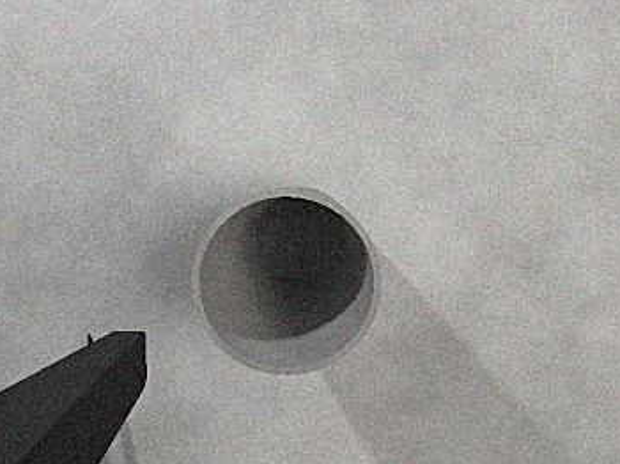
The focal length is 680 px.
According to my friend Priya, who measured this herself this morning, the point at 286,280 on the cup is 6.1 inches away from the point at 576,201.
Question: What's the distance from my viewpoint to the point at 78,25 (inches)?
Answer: The camera is 13.4 inches from the point at 78,25.

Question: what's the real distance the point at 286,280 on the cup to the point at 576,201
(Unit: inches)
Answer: It comes to 6.1 inches.

